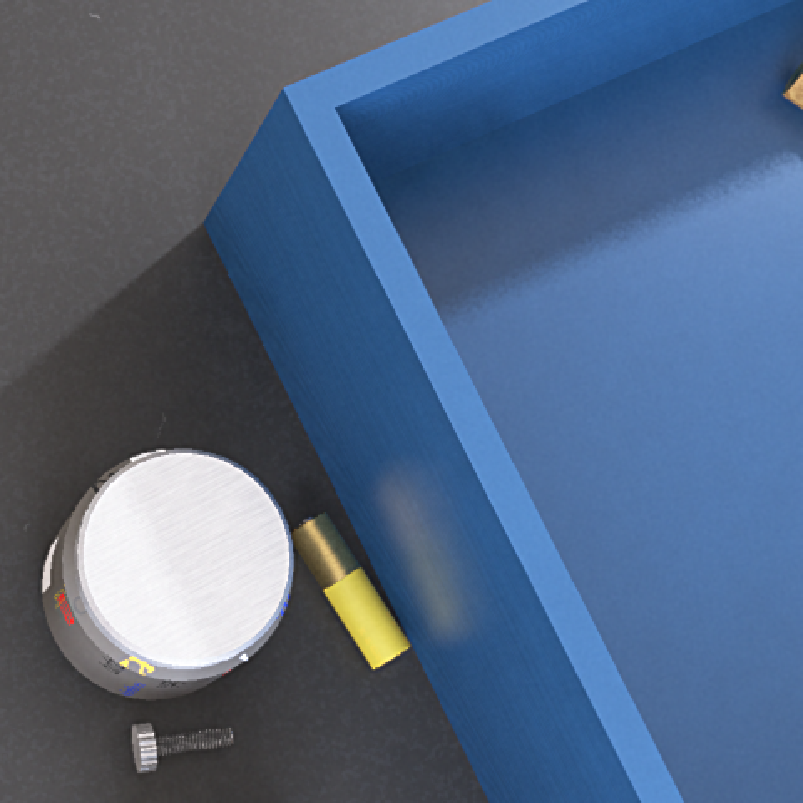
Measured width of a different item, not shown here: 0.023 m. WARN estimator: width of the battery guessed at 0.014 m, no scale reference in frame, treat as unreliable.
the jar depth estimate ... 0.936 m
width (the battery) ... 0.018 m
